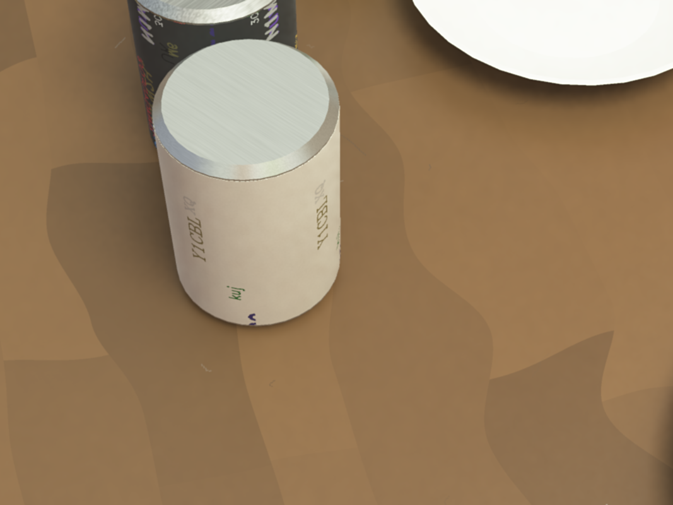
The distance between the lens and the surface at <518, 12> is 727 millimetres.
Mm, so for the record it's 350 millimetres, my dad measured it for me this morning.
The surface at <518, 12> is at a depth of 350 millimetres.
